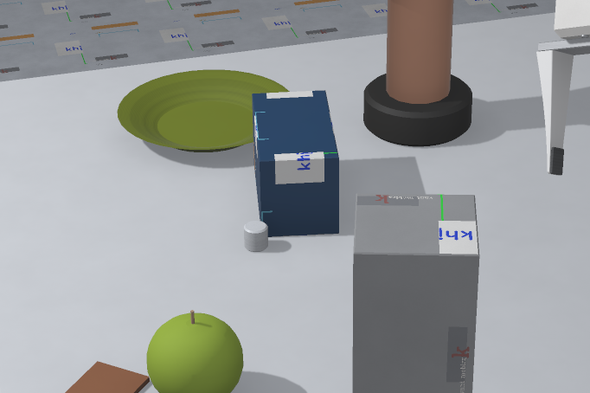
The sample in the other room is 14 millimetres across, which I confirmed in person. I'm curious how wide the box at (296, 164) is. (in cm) 6.9cm
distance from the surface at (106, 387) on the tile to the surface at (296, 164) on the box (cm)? 26.6cm
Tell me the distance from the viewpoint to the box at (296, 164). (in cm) 133.4cm
